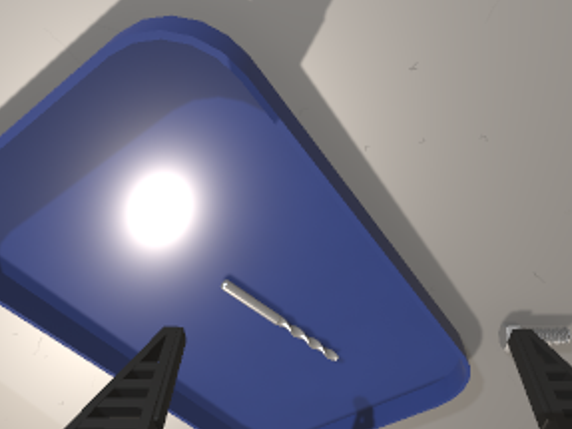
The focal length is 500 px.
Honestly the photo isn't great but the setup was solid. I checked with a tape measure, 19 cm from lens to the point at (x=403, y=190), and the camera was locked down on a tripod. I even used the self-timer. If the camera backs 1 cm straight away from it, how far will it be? 20 cm
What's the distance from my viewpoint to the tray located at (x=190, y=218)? 19.9 cm
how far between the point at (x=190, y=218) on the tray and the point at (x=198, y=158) 2.7 cm
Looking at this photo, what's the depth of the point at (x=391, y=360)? 24.4 cm
